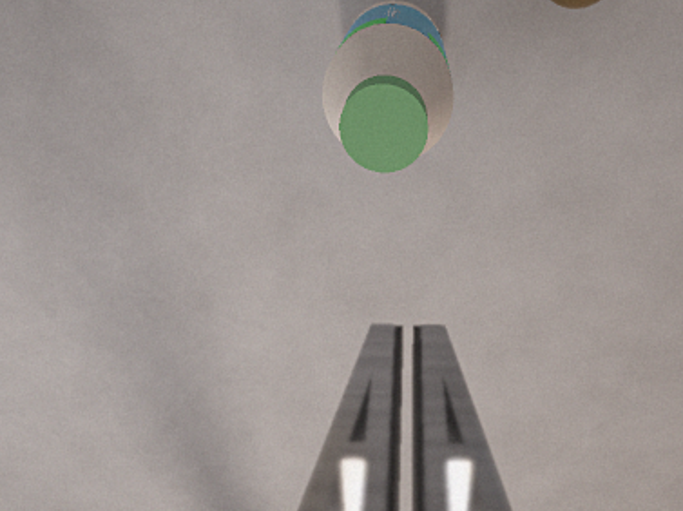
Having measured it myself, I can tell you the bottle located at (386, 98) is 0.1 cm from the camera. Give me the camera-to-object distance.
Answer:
About 19.2 cm, going by the photo. Is 0.1 cm a typo?
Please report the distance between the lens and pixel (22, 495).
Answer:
51.9 cm
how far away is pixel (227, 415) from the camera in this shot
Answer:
44.8 cm
